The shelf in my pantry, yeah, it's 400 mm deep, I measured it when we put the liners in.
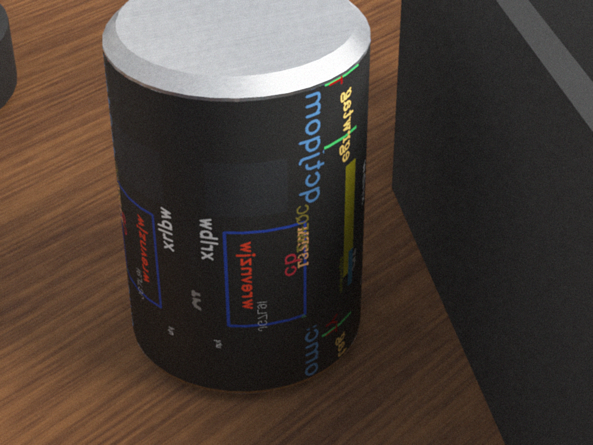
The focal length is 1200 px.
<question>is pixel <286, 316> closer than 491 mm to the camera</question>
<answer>yes</answer>
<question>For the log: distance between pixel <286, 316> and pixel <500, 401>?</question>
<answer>approximately 67 mm</answer>
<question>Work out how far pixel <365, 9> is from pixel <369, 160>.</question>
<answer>approximately 136 mm</answer>
